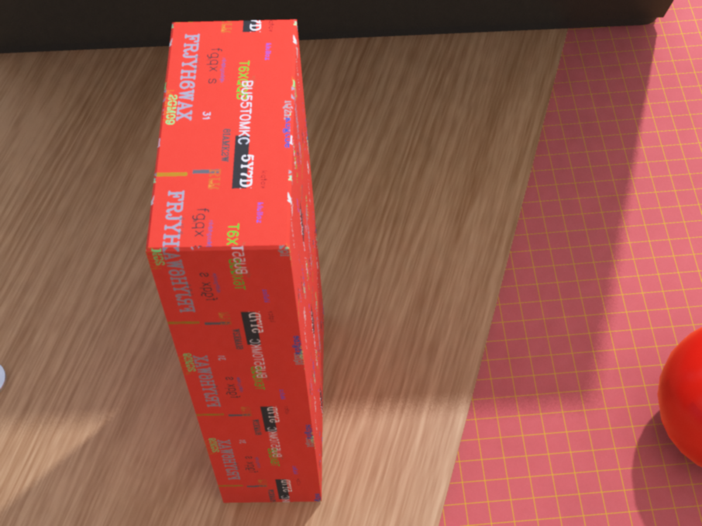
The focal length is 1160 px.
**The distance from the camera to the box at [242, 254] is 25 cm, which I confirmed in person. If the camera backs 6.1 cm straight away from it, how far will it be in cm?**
31.1 cm

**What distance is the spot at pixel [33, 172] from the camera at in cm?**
44.3 cm

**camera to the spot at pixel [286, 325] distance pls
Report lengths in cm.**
27.5 cm

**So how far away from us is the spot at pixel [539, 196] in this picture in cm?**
43.1 cm

